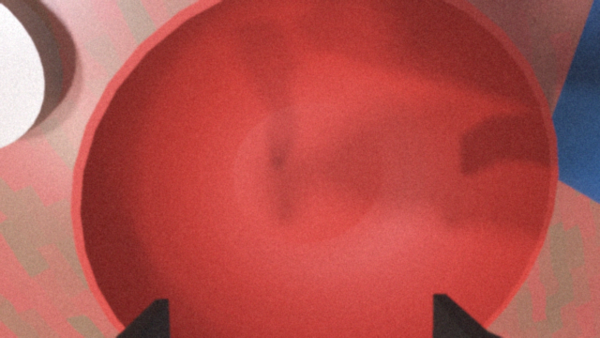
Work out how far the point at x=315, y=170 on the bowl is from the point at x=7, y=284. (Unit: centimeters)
16.3 cm
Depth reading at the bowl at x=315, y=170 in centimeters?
20.9 cm
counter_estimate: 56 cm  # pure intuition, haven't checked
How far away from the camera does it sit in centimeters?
20.9 cm
